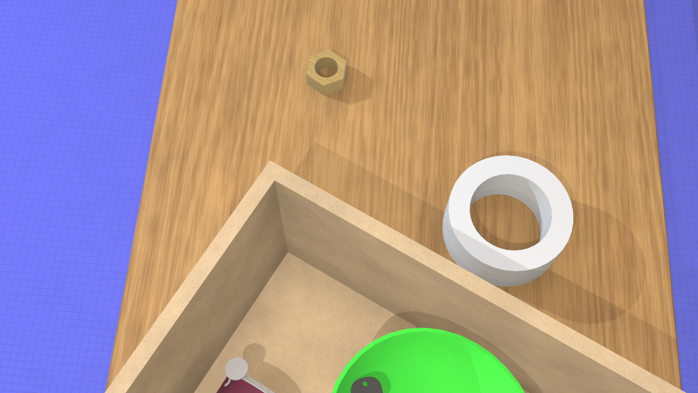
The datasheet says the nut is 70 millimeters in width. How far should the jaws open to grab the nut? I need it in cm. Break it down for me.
Actual span: about 7.0 cm (your figure)
There's nothing to calculate: the width is 7.0 cm.
